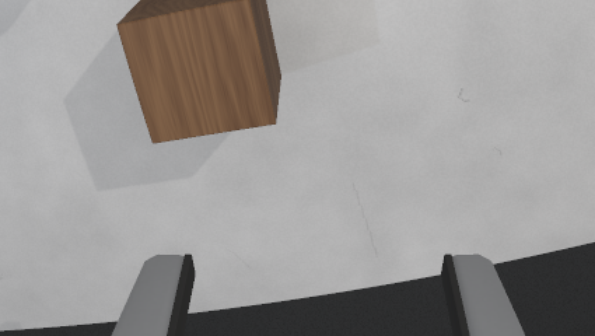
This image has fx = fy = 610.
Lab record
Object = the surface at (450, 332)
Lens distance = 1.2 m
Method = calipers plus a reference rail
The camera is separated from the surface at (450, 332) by 1.2 m.
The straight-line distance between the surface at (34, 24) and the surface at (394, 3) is 0.094 m.
